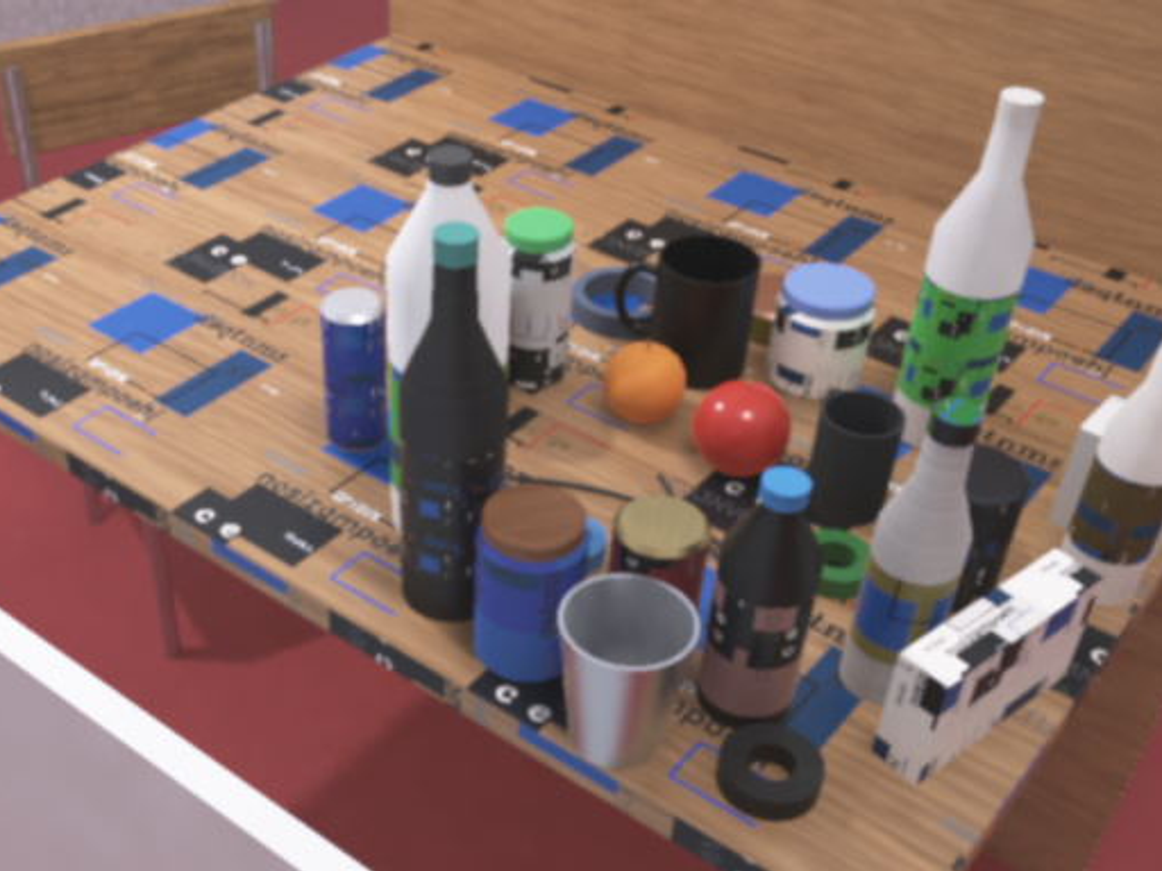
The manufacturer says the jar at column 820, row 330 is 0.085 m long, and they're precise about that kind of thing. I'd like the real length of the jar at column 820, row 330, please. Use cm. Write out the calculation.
Physical size ≈ 8.5 cm (your figure)
Answer: 8.5 cm
